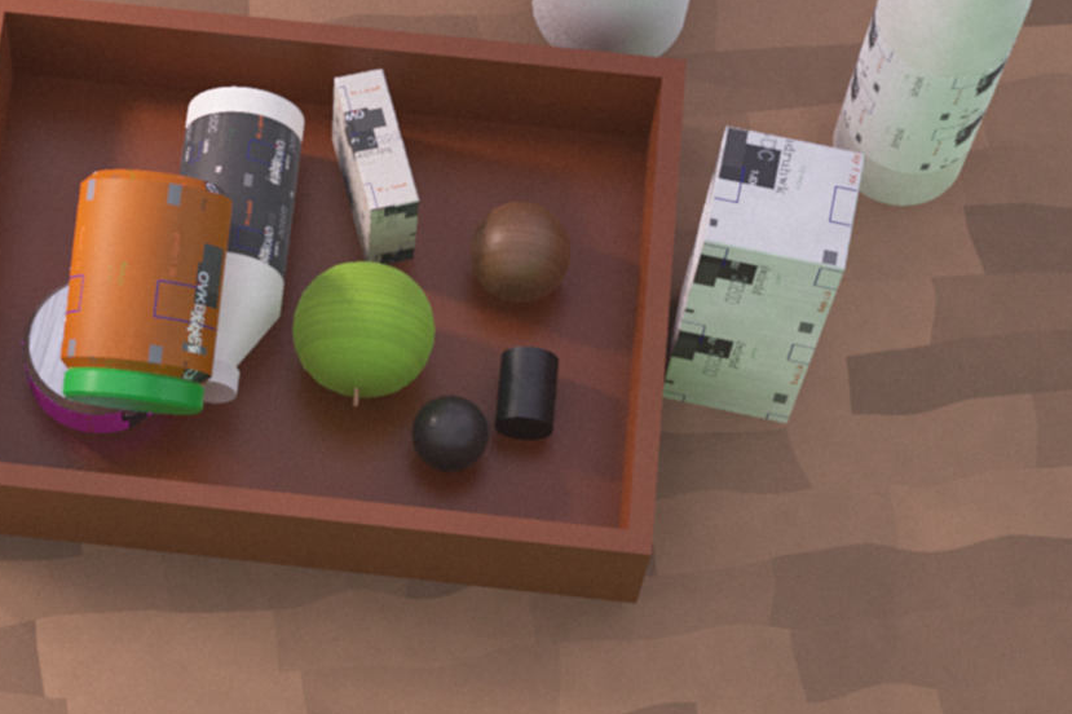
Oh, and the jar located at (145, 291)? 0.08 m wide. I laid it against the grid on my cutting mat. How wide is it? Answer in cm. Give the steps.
Physical size: about 8.0 cm (as stated)
Answer: 8.0 cm
